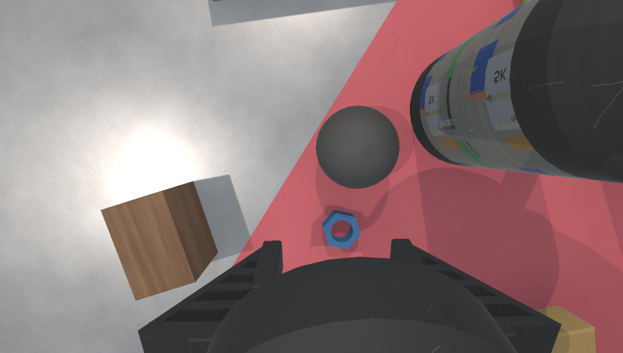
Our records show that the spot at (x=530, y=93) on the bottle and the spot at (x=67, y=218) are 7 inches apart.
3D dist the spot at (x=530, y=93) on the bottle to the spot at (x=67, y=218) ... 7 inches
